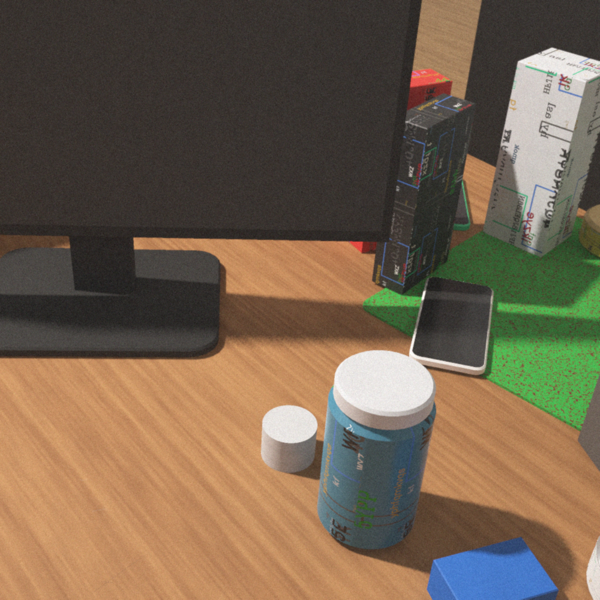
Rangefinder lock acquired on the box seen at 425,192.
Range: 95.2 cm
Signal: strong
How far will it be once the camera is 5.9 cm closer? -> That comes to 89.3 cm.
